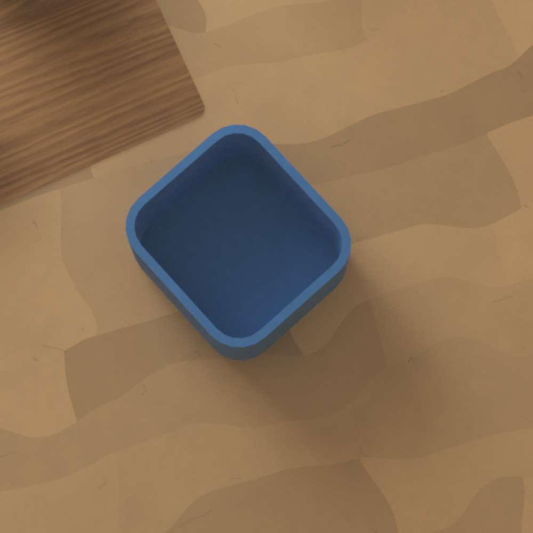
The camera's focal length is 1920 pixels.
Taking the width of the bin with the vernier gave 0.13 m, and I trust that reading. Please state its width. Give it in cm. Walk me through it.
Actual span ≈ 13.0 cm (as stated)
Answer: 13.0 cm
